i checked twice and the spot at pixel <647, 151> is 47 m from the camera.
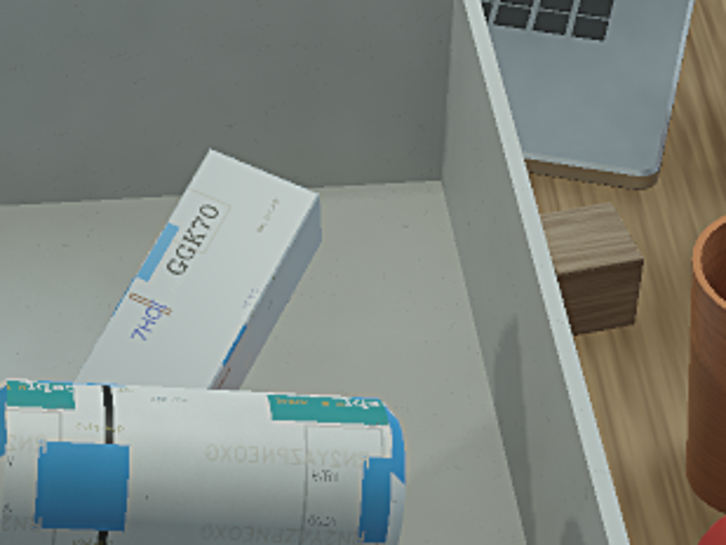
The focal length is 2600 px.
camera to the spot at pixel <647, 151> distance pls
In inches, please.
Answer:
That 47 m doesn't fit this picture. I'd estimate 47in.
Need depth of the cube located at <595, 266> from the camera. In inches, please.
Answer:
I'd estimate 43.1in.
